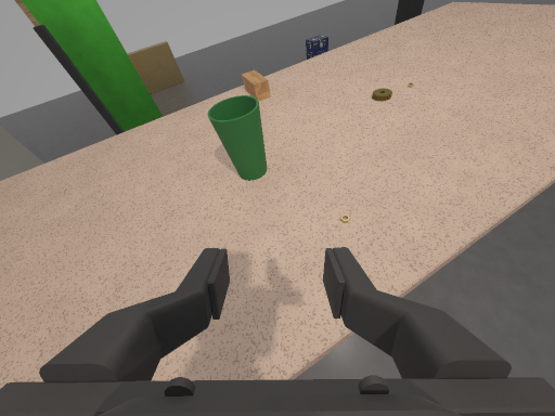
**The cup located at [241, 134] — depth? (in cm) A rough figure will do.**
30 centimeters

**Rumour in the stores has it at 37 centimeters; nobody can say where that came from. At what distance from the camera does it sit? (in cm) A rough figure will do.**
30 centimeters

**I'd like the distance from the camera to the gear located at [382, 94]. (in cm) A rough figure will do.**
46 centimeters

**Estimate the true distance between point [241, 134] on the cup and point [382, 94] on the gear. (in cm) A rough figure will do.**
33 centimeters

